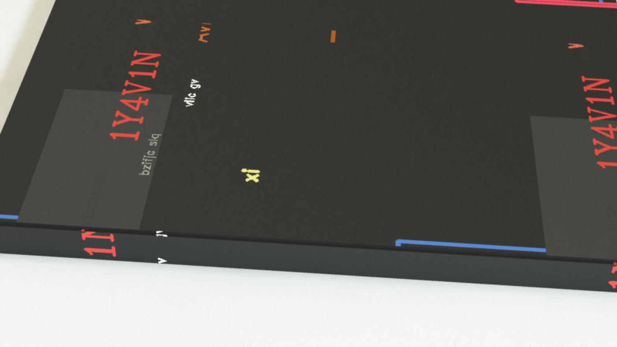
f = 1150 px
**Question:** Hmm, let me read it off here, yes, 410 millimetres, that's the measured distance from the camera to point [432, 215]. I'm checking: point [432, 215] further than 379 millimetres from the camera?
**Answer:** Yes

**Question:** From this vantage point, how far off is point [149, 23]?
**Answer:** 494 millimetres

